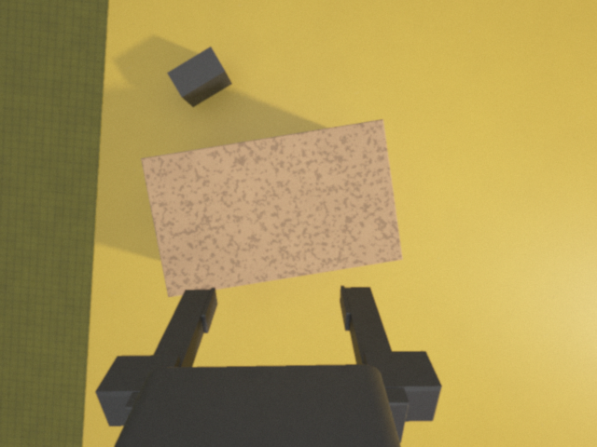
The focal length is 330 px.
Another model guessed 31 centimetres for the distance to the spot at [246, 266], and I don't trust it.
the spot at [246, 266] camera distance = 24.5 centimetres
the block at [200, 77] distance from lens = 28.8 centimetres
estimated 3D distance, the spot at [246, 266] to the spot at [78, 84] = 113.8 centimetres
